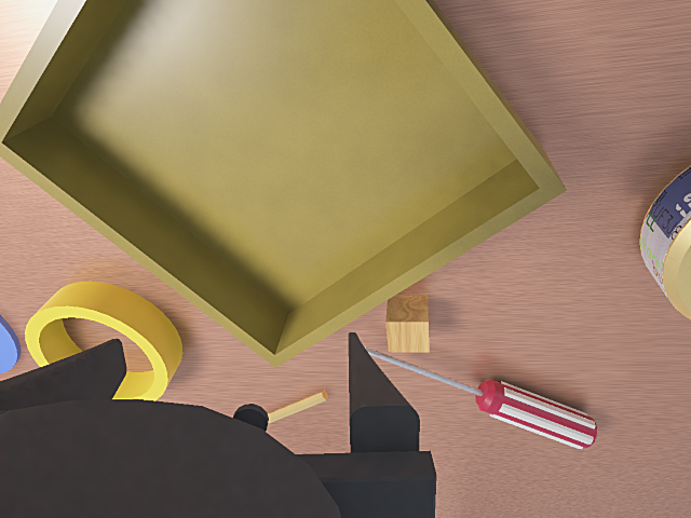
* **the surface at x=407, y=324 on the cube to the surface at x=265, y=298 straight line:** 9 centimeters.
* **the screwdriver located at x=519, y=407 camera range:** 29 centimeters.
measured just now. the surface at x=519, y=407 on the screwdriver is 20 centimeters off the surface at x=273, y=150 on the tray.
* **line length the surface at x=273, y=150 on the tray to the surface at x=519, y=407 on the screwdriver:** 20 centimeters.
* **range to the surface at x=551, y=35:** 18 centimeters.
